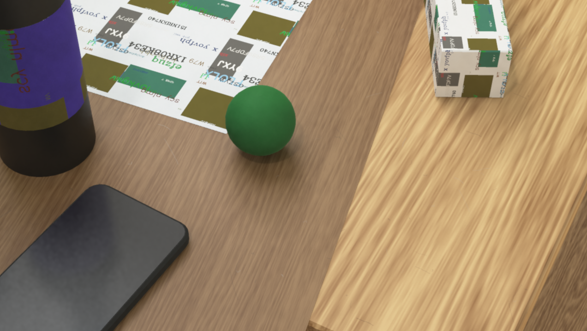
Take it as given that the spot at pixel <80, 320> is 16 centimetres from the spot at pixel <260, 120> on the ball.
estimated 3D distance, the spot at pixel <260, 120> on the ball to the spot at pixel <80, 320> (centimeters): 16
